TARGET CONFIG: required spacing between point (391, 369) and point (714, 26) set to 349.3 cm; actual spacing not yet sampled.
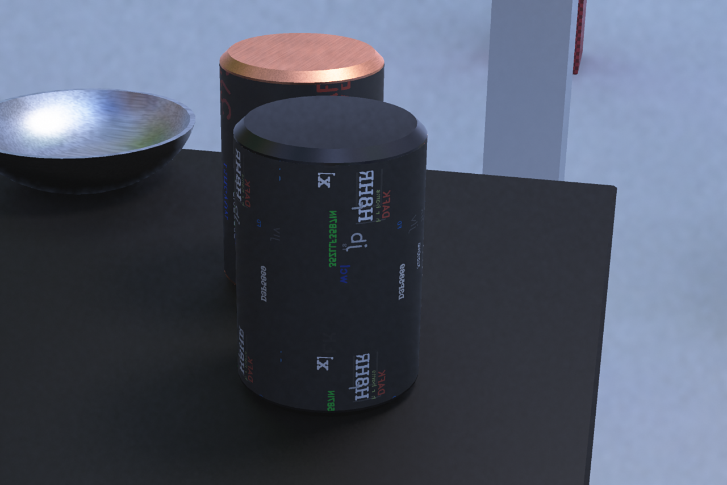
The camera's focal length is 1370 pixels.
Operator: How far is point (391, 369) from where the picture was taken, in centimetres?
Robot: 53.1 centimeters
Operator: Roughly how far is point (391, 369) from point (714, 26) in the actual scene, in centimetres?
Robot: 383.8 centimeters
